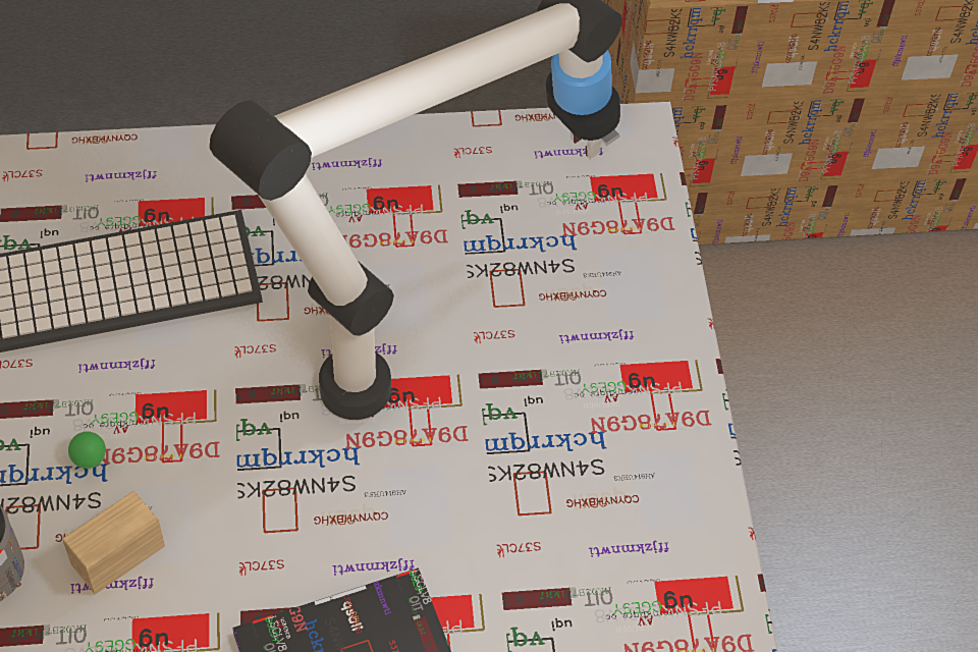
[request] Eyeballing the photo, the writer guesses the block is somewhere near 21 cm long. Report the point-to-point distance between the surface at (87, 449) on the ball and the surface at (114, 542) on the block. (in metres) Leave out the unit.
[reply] 0.13
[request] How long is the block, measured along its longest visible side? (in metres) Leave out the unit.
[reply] 0.1
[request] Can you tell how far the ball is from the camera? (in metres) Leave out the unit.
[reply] 1.95
